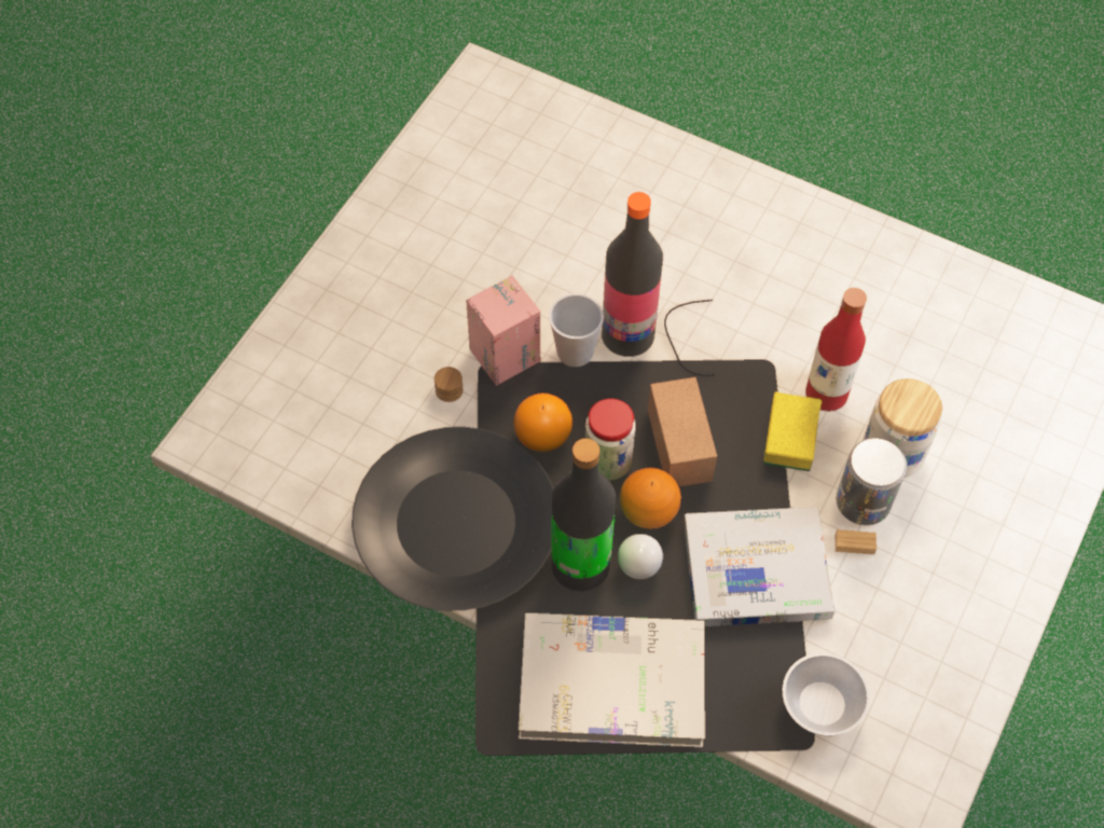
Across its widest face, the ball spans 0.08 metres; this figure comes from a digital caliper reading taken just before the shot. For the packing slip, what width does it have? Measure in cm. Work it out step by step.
True size = 8.0 cm (as stated)
Answer: 8.0 cm
